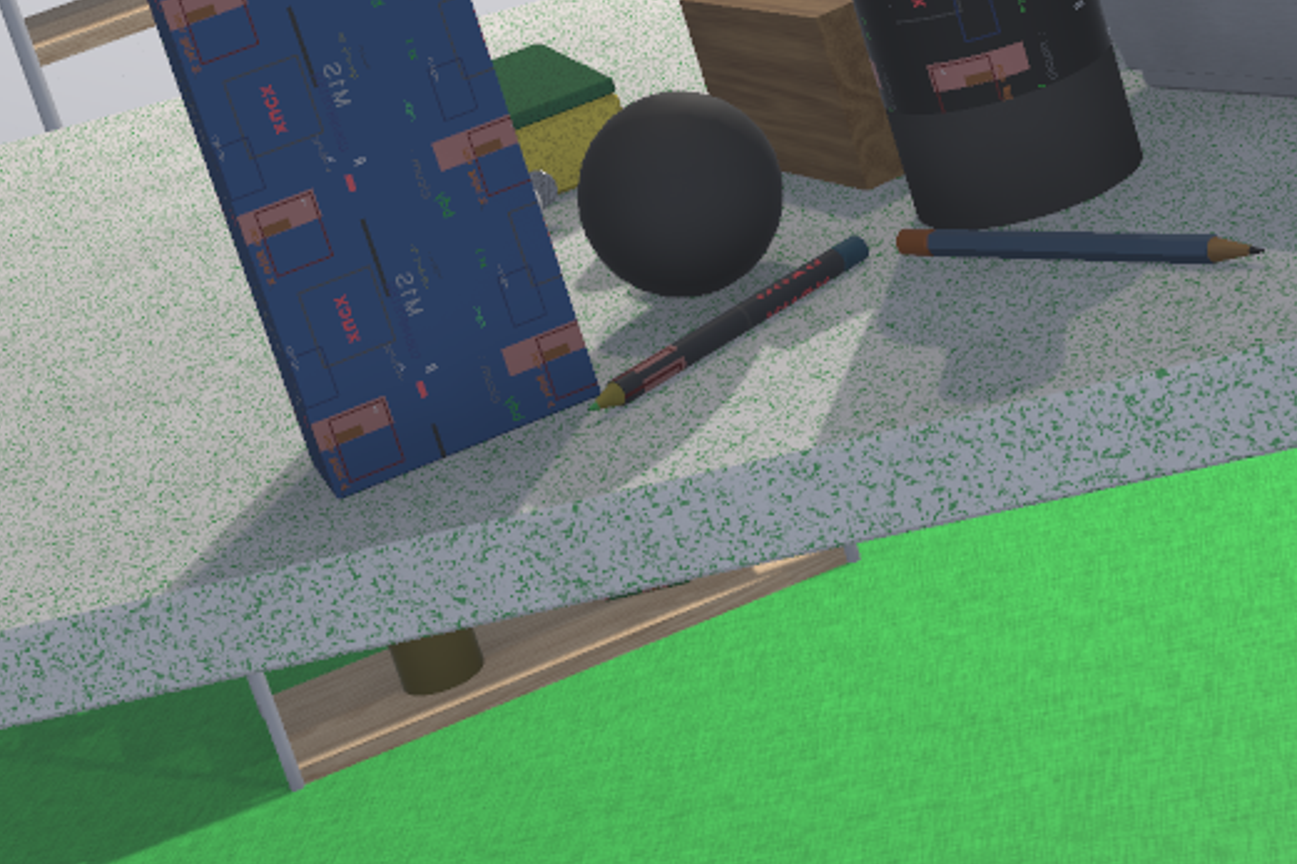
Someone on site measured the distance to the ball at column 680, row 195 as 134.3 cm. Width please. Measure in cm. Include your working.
Depth = 134.3 cm, as given
Opposite edges: (578, 195), (782, 195)
Span in the image = 782 - 578 = 204 px
Focal length ≈ 3080 px
Physical span = depth * span in the image / focal length = 134.3 * 204 / 3080 = 8.9 cm
